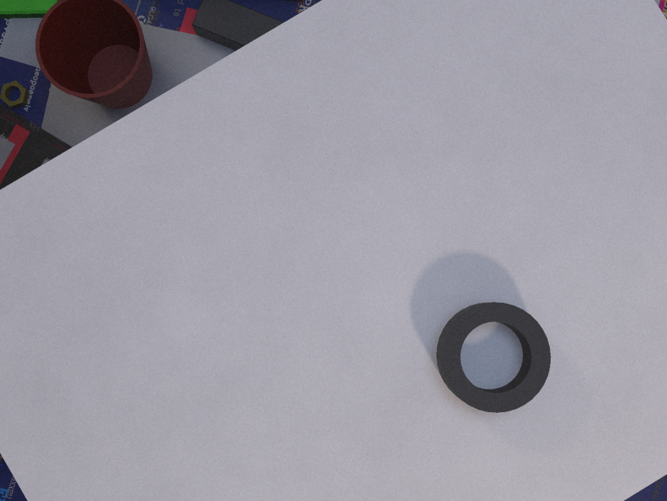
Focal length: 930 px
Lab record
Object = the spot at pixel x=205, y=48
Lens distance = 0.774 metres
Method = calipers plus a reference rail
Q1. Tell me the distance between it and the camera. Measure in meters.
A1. You said it's 0.774 m.

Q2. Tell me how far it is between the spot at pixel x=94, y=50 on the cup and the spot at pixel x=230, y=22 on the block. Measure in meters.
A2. It comes to 0.117 m.

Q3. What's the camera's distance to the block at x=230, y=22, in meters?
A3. 0.745 m from the camera.

